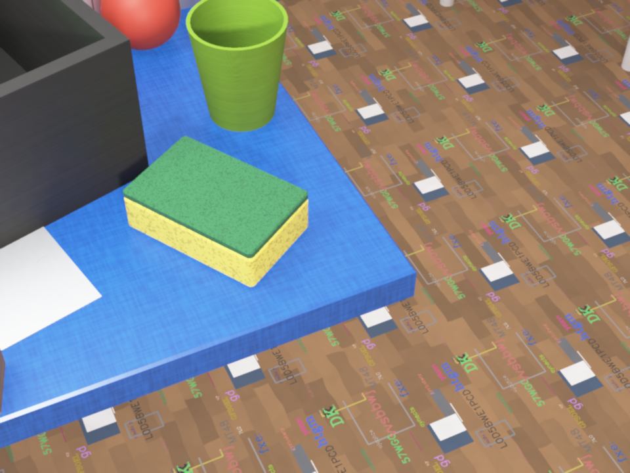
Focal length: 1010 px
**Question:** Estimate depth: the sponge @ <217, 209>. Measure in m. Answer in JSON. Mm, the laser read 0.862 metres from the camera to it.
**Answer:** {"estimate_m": 0.862}

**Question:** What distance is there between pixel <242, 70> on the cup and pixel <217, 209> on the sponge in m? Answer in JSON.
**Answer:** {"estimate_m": 0.149}

